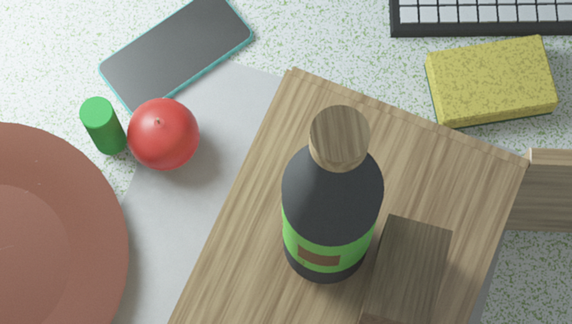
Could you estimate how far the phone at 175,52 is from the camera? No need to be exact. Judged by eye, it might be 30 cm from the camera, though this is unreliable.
96 cm

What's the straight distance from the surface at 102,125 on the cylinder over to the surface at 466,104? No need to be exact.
33 cm

